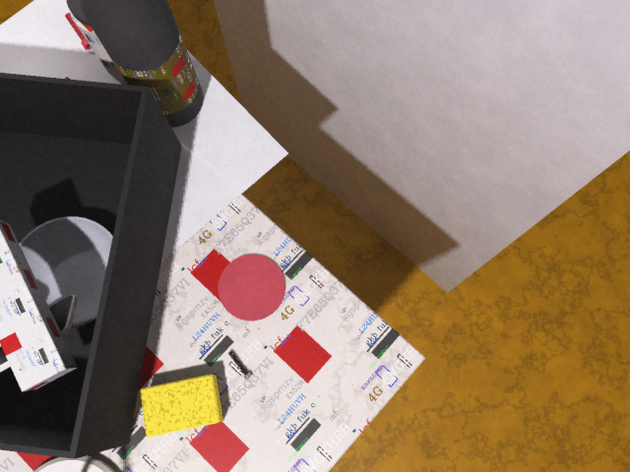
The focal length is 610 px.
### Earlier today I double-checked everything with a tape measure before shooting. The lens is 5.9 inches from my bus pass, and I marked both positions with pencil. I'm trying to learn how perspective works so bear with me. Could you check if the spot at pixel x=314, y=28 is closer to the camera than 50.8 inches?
yep

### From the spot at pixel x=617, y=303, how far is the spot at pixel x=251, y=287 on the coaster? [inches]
50.6 inches

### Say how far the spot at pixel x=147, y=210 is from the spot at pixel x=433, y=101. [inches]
18.5 inches

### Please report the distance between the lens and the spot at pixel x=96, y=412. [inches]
24.9 inches

